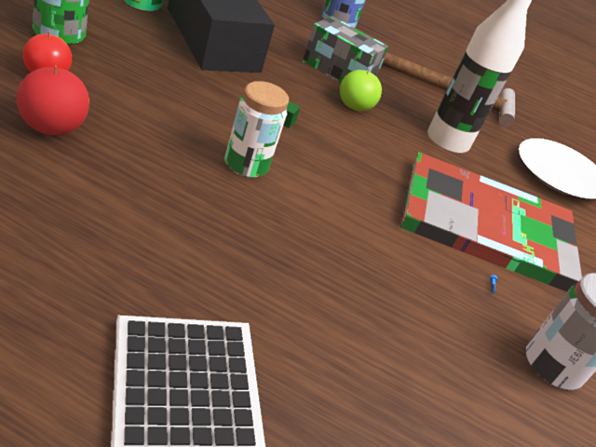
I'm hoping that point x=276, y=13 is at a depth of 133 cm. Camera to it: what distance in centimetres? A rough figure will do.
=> Roughly 132 cm.
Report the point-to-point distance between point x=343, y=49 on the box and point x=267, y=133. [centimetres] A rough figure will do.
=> approx 36 cm
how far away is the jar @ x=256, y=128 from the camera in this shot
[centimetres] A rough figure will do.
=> Somewhere near 85 cm.
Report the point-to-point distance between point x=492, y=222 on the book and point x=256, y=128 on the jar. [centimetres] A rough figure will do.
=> It comes to 35 cm.
